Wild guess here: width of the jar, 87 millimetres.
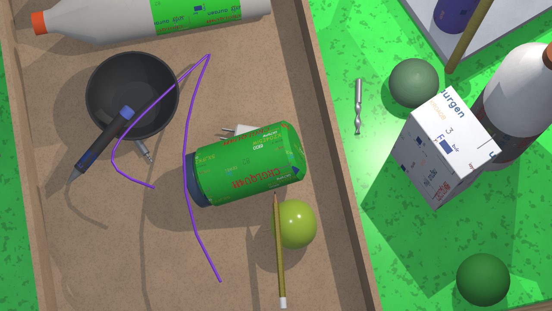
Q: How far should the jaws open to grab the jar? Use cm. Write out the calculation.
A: Distance from the camera: about 117.2 cm
Opposite edges: (235, 136), (253, 194)
Apparent size = sqrt((253 - 235)^2 + (194 - 136)^2) = 61 px
Focal length: about 950 px
Physical size = distance from the camera * apparent size / focal length = 117.2 * 61 / 950 = 7.5 cm
